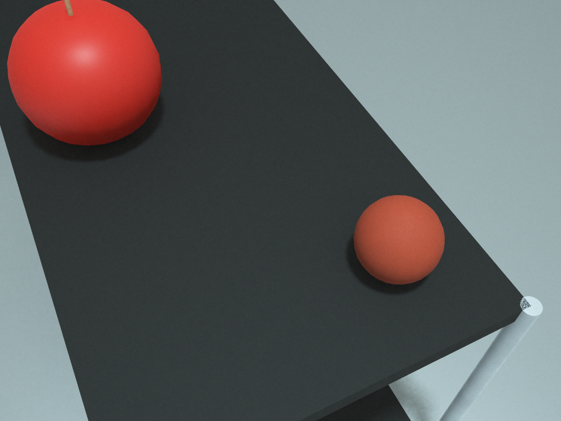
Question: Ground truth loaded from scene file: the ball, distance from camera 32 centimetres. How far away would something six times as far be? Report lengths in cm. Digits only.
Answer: 192

